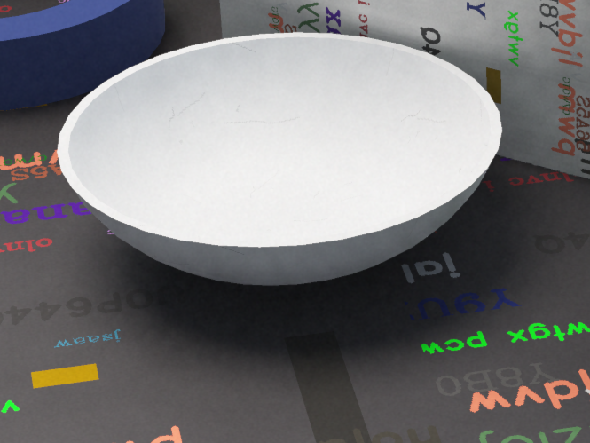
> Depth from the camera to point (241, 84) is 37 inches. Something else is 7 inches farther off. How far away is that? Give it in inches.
44 inches.
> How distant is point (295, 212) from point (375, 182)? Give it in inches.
About 1.3 inches.
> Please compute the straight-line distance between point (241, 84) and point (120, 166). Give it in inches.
About 2.5 inches.
